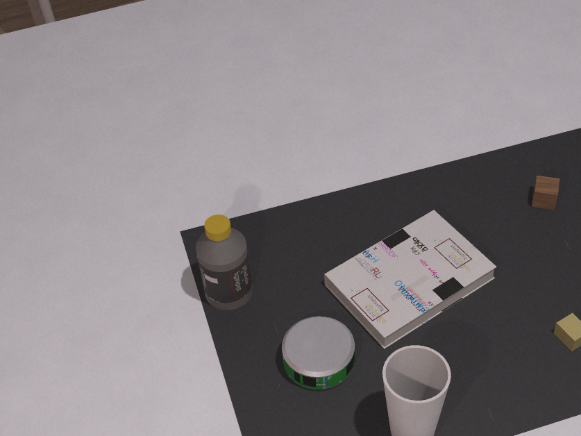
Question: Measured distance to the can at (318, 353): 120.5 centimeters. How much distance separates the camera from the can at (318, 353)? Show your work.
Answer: Depth ≈ 120.5 cm, as given
No estimate is needed, so the answer is 120.5 cm.
